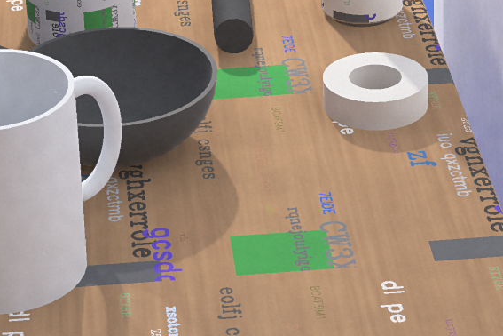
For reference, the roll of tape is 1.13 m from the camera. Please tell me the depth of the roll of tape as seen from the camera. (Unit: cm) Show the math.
Distance ≈ 113.0 cm (as stated)
Answer: 113.0 cm
